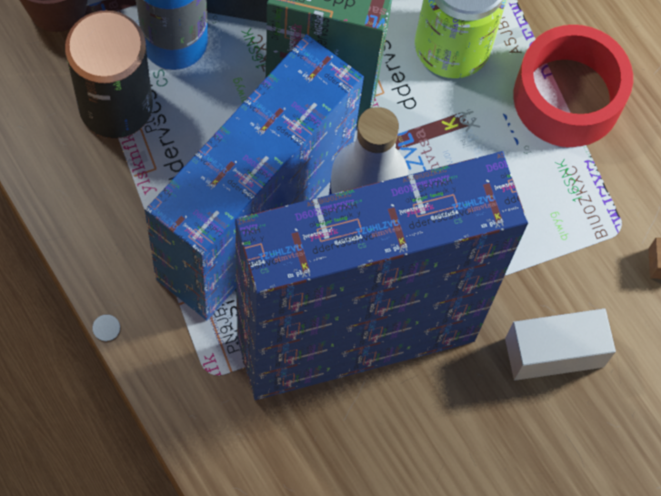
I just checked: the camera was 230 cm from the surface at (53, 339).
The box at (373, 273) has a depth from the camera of 114.6 cm.
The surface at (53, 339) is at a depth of 230 cm.
